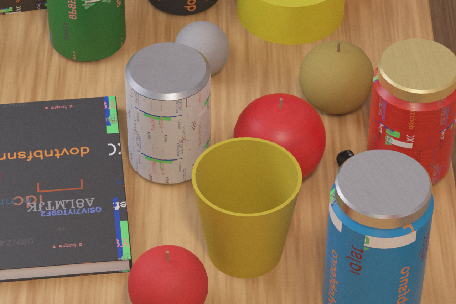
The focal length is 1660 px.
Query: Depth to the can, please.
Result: Roughly 141cm.
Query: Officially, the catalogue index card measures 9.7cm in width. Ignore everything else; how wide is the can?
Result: Roughly 7cm.
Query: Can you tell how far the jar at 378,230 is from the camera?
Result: Roughly 127cm.
